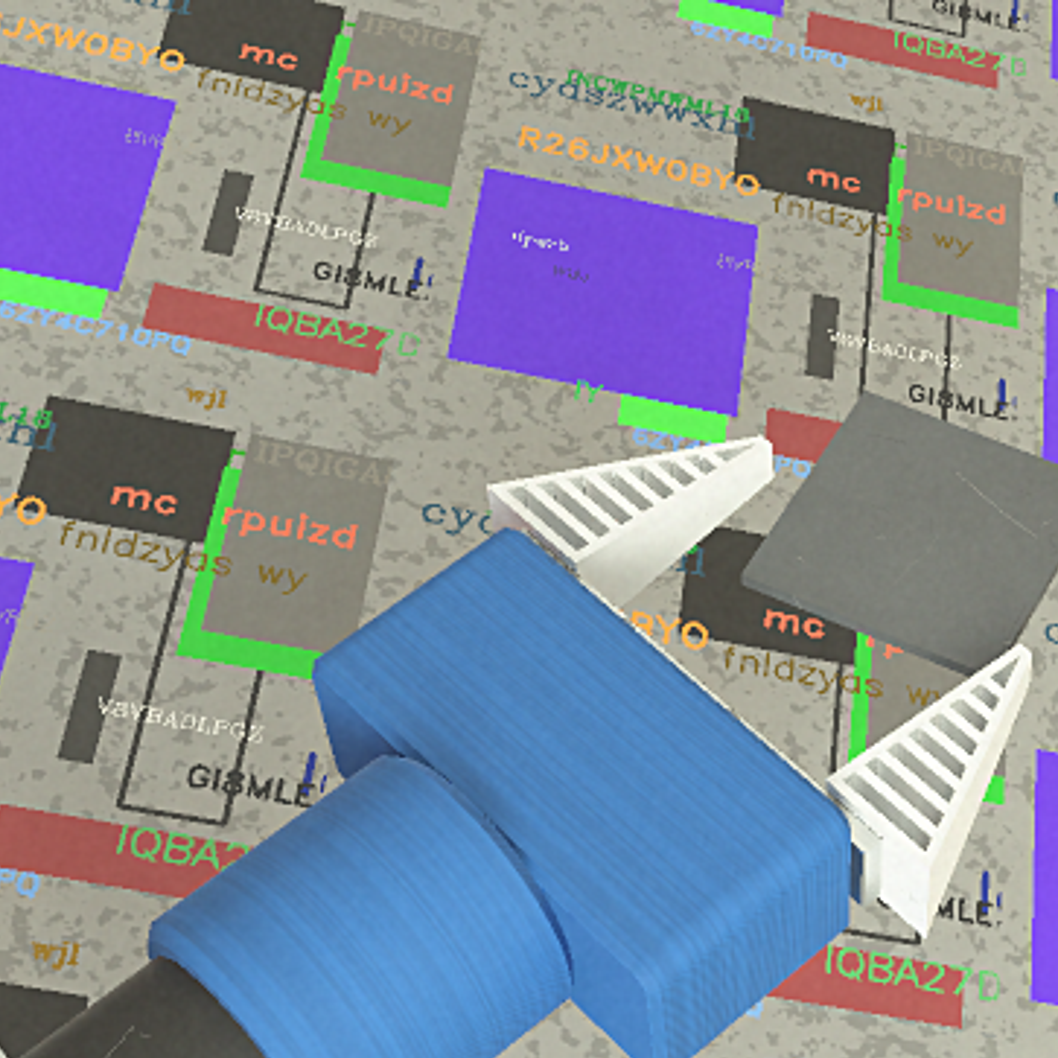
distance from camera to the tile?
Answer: About 630 mm
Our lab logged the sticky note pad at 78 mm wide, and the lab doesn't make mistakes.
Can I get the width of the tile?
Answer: About 64 mm
